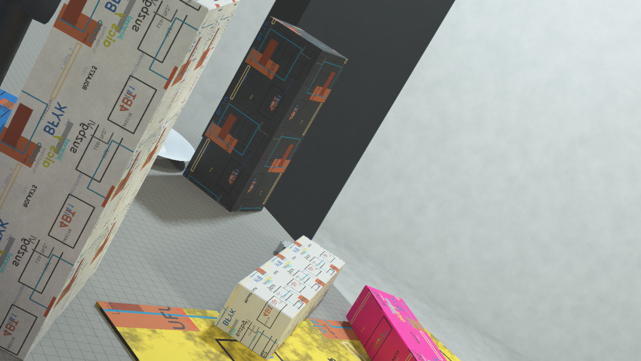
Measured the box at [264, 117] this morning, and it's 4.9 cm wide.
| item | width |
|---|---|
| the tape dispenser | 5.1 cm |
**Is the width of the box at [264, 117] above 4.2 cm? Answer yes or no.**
yes

